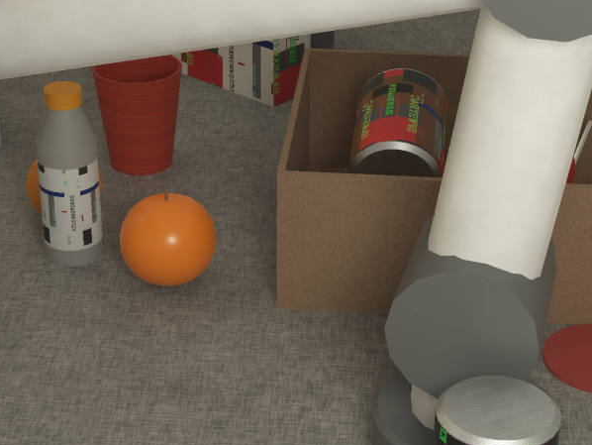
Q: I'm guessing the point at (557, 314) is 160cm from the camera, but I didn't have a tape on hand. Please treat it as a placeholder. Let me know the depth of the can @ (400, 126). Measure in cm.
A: Maybe 114.5cm.
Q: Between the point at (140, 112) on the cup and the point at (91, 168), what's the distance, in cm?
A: About 15.4cm, straight-line.
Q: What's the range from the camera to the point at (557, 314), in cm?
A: Maybe 115.5cm.
